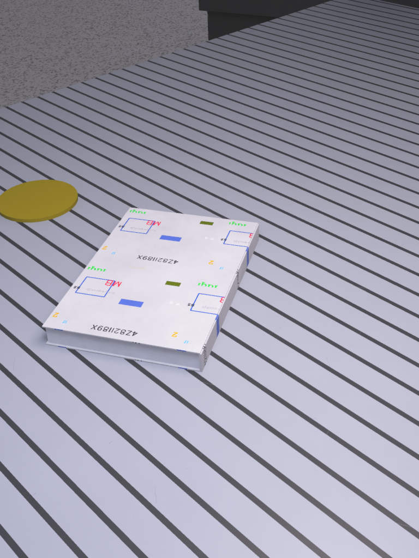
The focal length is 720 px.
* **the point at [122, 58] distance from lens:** 333.7 cm
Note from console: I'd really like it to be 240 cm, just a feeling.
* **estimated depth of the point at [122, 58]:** 333.7 cm
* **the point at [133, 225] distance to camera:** 68.6 cm
